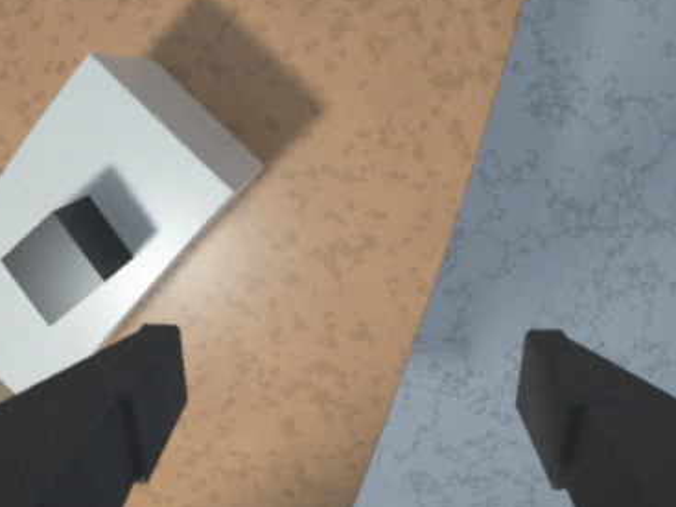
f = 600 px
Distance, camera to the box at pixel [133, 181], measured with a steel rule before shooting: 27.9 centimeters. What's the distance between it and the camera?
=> Seen from the camera, the box at pixel [133, 181] lies at a depth of 27.9 centimeters.
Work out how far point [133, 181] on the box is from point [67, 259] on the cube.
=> Taking depth into account, point [133, 181] on the box and point [67, 259] on the cube are 5.3 centimeters apart.
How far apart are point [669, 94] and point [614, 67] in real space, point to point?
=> The Euclidean distance from point [669, 94] to point [614, 67] measures 14.9 centimeters.
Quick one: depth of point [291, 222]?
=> Measured from the camera, point [291, 222] is 38.4 centimeters away.
